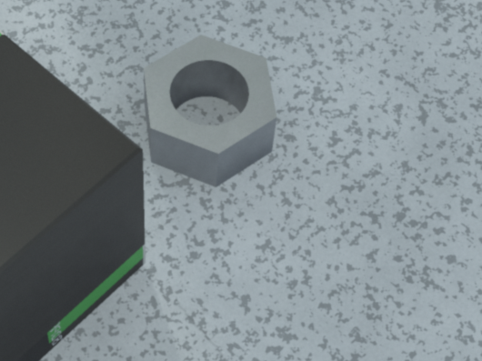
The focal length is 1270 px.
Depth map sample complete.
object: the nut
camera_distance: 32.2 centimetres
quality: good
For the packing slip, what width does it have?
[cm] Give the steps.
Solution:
Distance from the camera = 32.2 cm (from the question)
Edge pixels: (145, 117), (274, 103)
Apparent size = √((274 - 145)² + (117 - 103)²) = 130 px
Real size = distance from the camera × apparent size / focal length = 32.2 × 130 / 1270 = 3.3 cm
